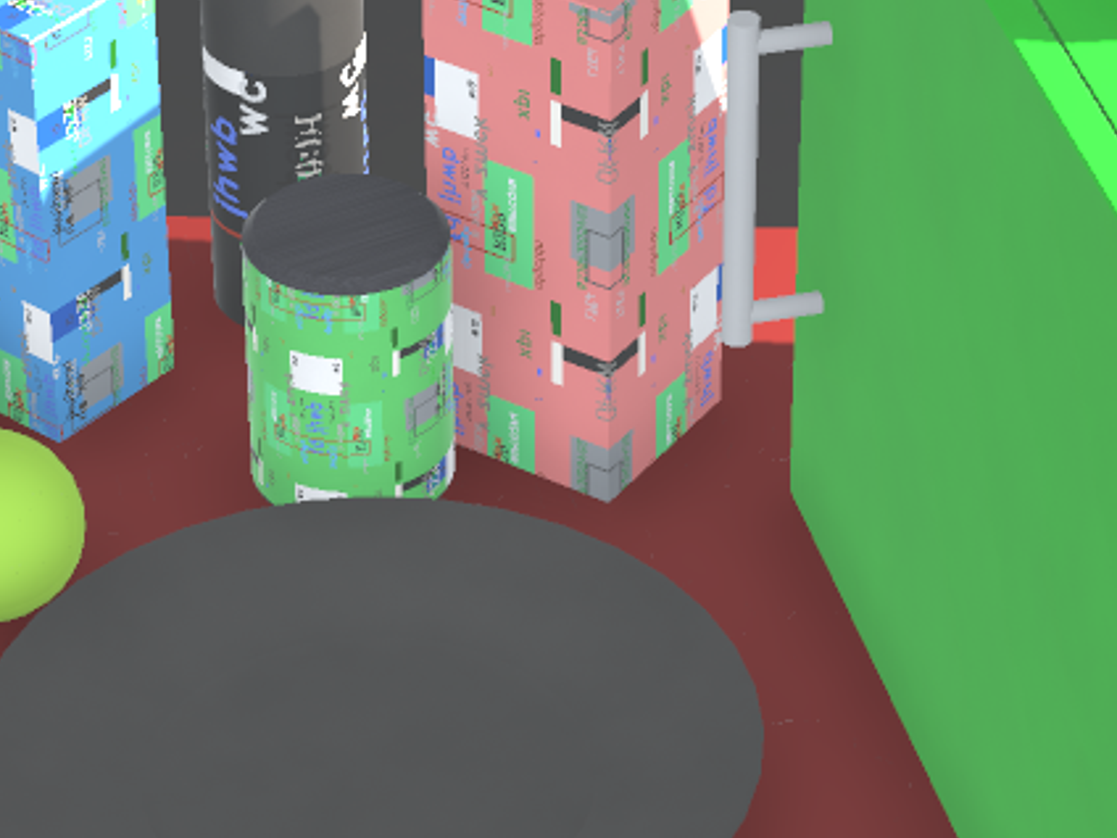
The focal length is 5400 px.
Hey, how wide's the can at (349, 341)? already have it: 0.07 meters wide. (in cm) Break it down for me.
Physical size = 7.0 cm, as given
So the width is 7.0 cm.
